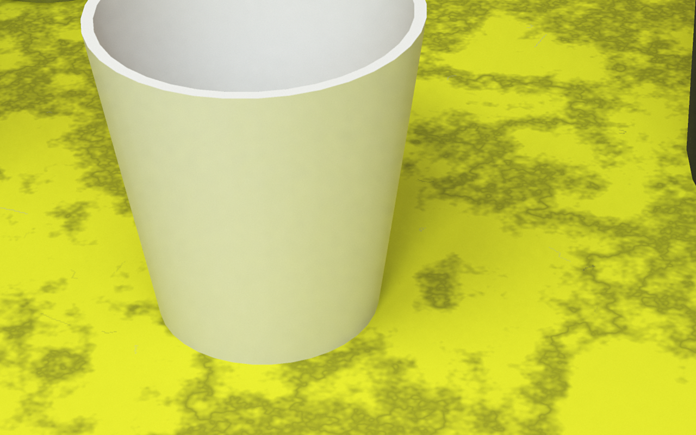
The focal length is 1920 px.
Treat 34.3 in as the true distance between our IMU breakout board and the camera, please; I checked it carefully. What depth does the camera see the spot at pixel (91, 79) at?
24.7 in.
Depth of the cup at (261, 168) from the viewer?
17.9 in.
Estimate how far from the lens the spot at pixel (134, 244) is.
21.5 in.
